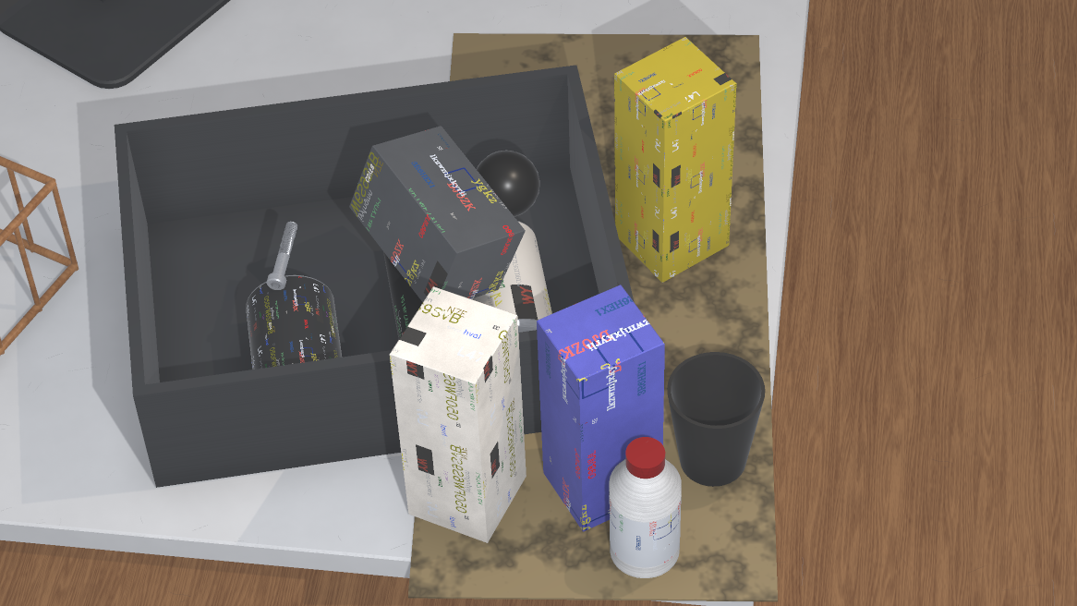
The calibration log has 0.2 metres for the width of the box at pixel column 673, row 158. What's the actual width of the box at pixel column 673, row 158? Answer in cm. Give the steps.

True span = 20.0 cm (as stated)
No estimate is needed, so the answer is 20.0 cm.
